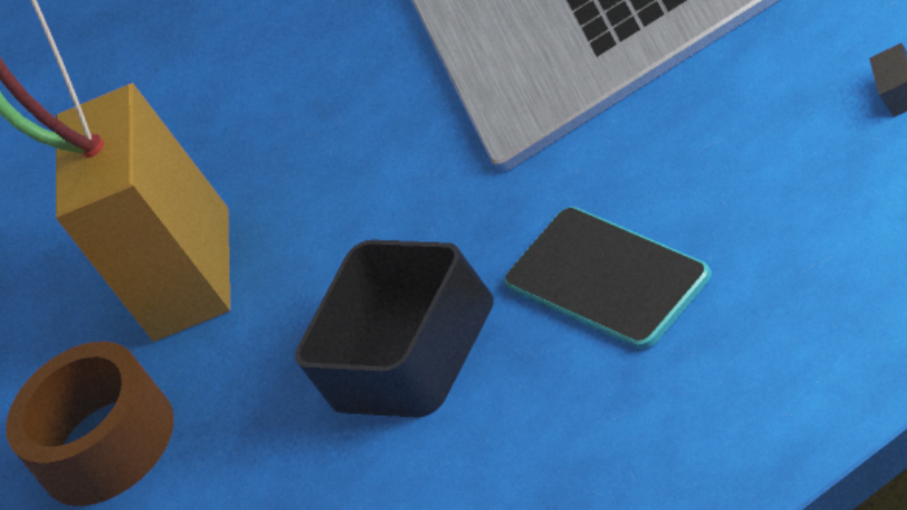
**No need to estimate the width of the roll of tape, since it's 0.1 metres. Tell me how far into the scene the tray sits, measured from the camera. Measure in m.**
4.61 metres

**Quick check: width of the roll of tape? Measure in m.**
0.1 metres

